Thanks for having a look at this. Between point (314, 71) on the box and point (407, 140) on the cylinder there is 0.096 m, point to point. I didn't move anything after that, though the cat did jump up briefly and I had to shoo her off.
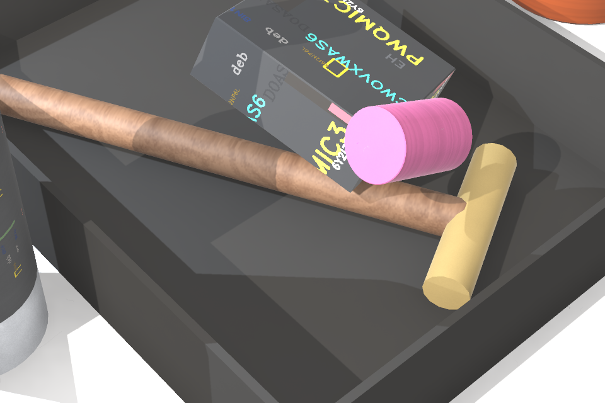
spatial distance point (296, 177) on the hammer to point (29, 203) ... 0.159 m
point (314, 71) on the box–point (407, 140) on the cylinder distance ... 0.096 m
